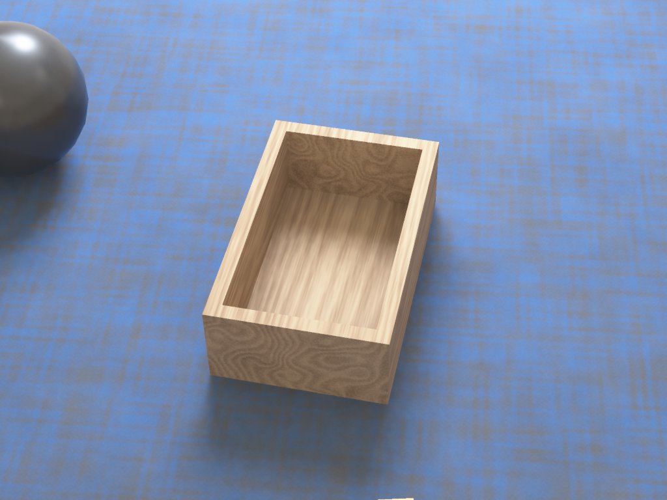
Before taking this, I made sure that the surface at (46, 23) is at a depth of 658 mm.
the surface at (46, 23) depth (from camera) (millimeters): 658
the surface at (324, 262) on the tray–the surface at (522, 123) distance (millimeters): 127
